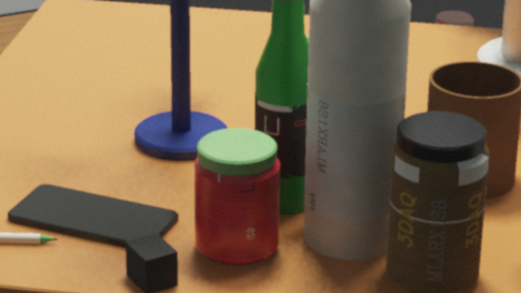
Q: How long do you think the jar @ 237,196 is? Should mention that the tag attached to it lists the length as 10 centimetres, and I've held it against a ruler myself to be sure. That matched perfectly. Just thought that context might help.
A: 10 centimetres
